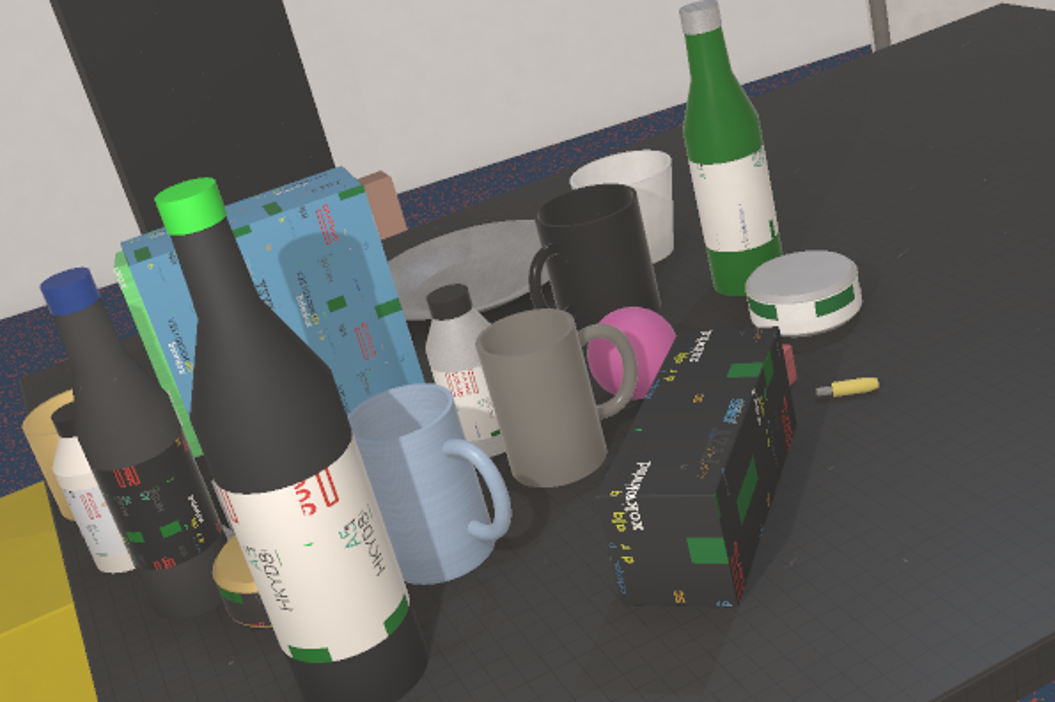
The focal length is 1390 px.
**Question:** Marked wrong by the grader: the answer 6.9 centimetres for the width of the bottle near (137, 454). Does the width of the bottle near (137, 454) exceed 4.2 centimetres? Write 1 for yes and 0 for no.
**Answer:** 1

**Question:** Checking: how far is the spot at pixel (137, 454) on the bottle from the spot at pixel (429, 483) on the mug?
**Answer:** 17.9 centimetres

